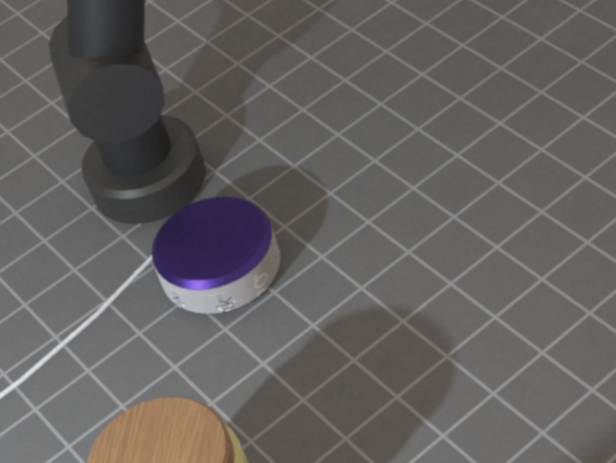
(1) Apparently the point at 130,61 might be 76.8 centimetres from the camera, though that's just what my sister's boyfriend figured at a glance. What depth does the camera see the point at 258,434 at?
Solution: 89.6 centimetres
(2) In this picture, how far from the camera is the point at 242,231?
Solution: 97.1 centimetres
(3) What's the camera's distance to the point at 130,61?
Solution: 95.3 centimetres
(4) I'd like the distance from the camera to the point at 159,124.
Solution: 102.1 centimetres
